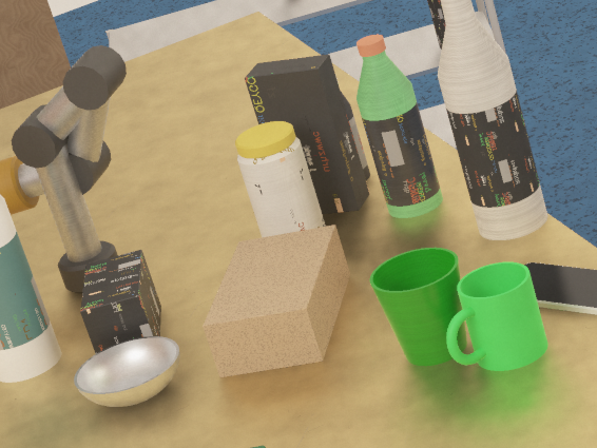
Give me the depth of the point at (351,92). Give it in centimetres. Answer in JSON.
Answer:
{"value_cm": 277}
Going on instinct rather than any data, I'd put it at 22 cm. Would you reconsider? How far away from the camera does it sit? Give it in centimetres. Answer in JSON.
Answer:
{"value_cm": 277}
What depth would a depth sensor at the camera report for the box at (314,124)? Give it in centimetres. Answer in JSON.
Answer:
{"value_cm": 239}
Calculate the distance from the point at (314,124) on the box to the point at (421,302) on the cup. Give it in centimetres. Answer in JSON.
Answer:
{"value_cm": 44}
